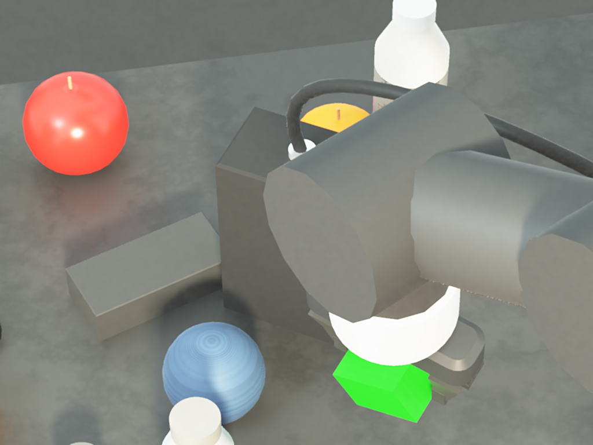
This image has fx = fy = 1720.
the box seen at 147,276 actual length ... 0.106 m.
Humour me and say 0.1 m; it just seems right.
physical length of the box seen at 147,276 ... 0.106 m.
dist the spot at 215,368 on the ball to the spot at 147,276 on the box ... 0.122 m.
